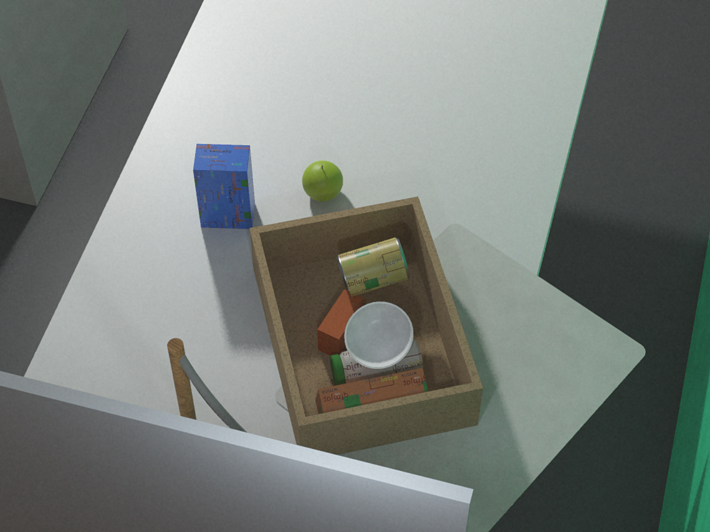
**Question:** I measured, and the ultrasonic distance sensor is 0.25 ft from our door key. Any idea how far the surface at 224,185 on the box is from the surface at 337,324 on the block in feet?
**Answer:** ~1.1 ft

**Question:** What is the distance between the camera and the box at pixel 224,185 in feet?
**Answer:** Around 8.4 ft.

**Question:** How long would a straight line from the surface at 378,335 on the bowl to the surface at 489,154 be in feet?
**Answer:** 1.7 ft

